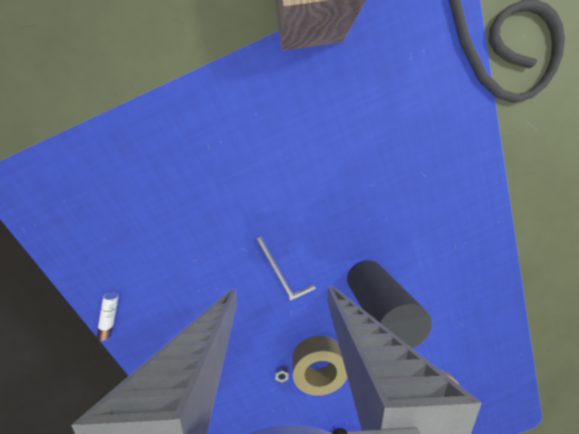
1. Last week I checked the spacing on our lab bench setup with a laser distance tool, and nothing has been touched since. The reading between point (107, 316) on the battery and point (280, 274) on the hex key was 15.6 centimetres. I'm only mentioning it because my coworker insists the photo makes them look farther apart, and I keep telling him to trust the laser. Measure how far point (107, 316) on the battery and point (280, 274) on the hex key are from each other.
15.6 centimetres
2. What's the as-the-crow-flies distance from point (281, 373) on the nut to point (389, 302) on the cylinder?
approx. 15.7 centimetres
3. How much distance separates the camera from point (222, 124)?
approx. 16.5 centimetres
